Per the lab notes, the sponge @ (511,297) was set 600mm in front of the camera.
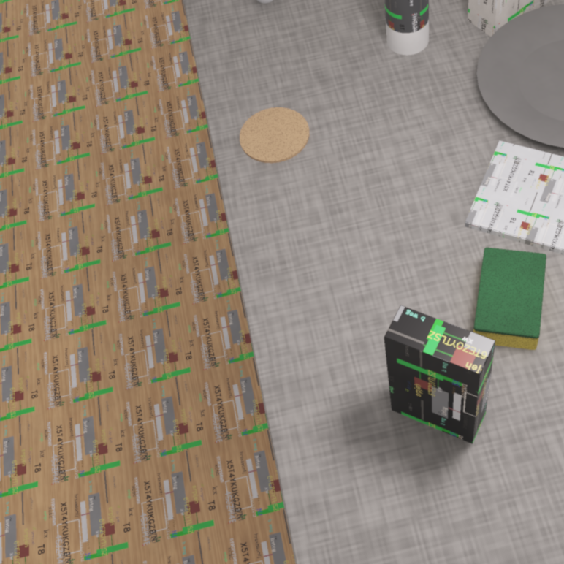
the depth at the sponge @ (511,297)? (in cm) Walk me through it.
Depth = 60.0 cm, as given
No estimate is needed, so the answer is 60.0 cm.
